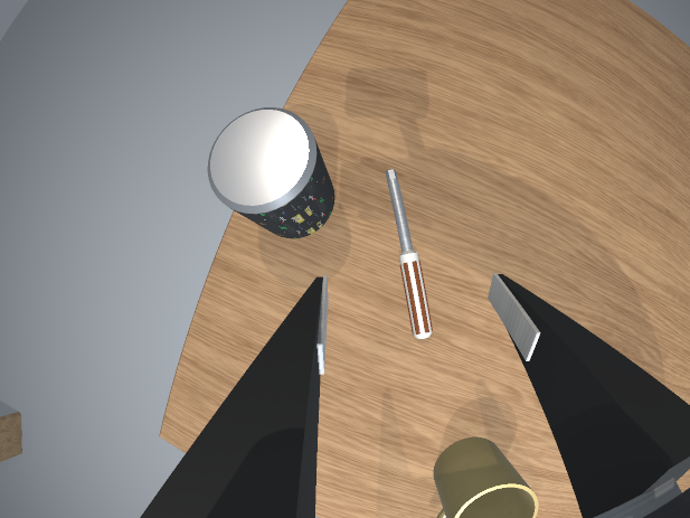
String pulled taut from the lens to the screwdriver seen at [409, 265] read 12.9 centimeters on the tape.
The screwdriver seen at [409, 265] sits 12.9 centimeters from the camera.
